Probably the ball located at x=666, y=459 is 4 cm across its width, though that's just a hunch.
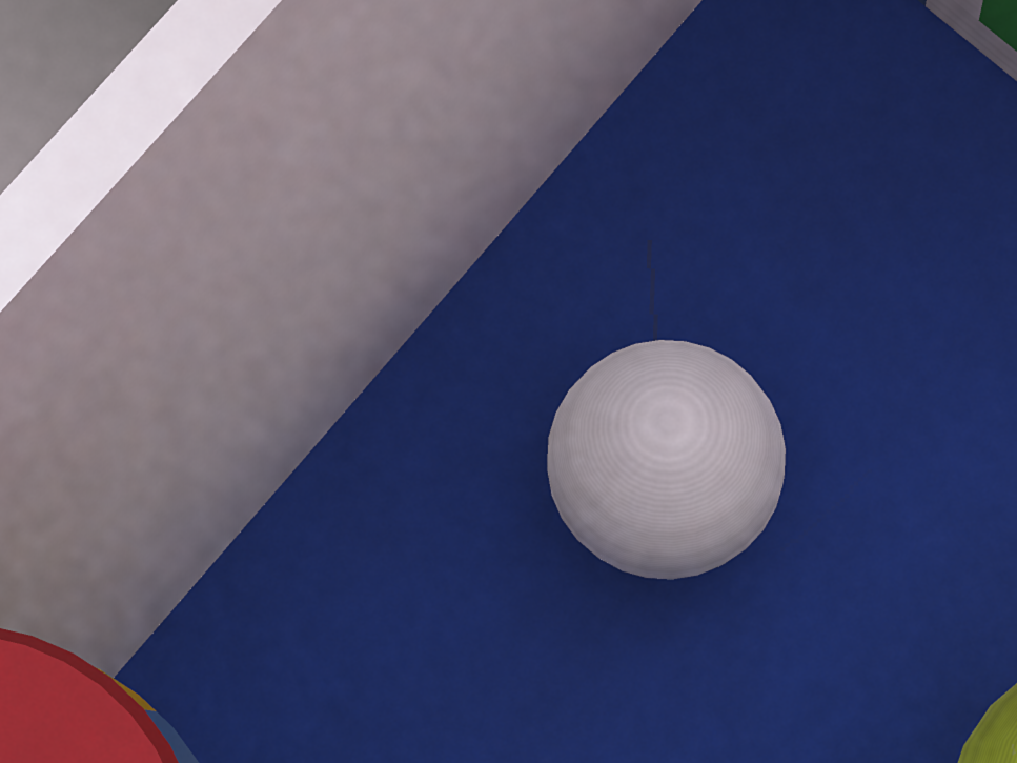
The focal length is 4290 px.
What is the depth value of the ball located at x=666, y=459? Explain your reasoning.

Real size ≈ 3.9 cm
Edges: (580, 379), (752, 540)
Size in the image = √((752 − 580)² + (540 − 379)²) = 236 px
Depth = focal length × real size / size in the image = 4290 × 3.9 / 236 = 70.9 cm
